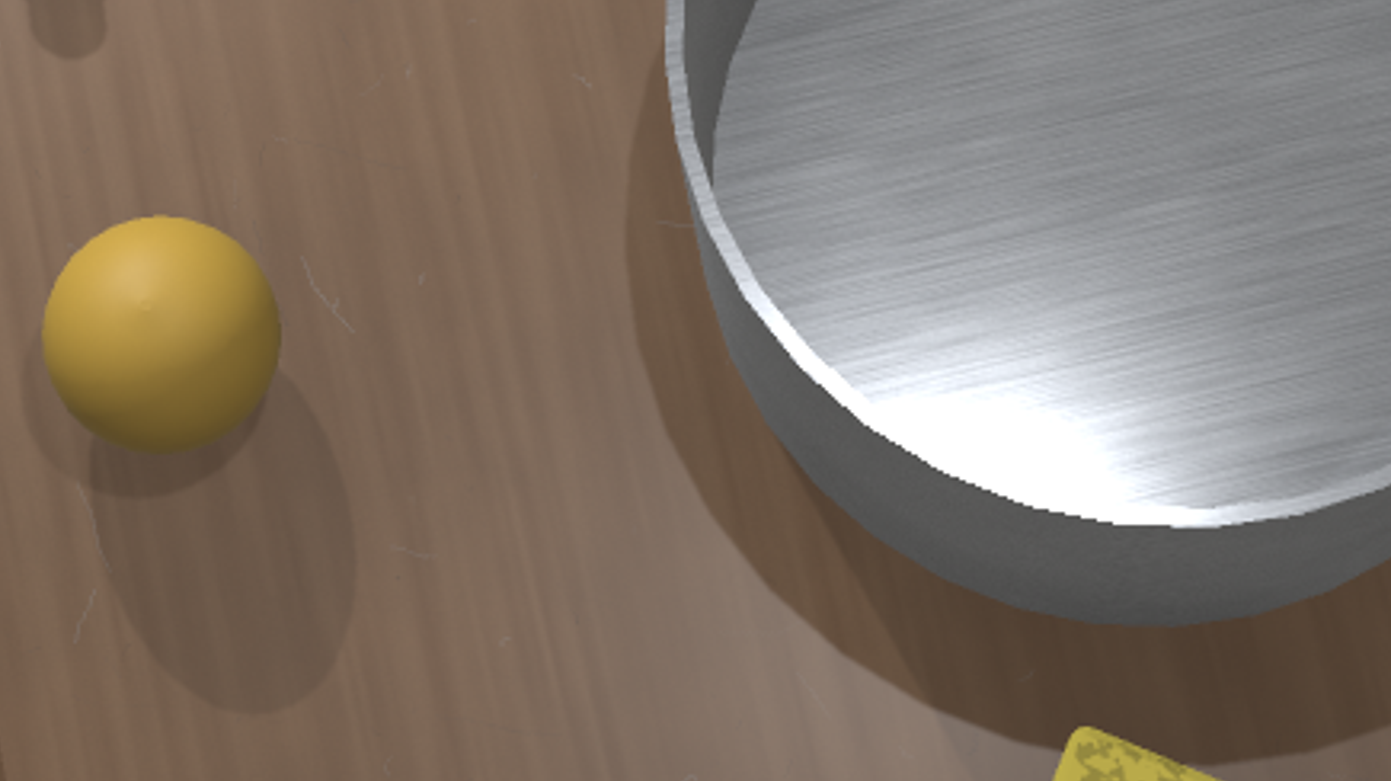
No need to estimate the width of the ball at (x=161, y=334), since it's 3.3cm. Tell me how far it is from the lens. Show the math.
Actual size ~ 3.3 cm (your figure)
Opposite edges: (43, 336), (279, 336)
Size in pixels = 279 - 43 = 236 px
Focal length ~ 5090 px
Distance from the camera = focal length * actual size / size in pixels = 5090 * 3.3 / 236 = 71.2 cm
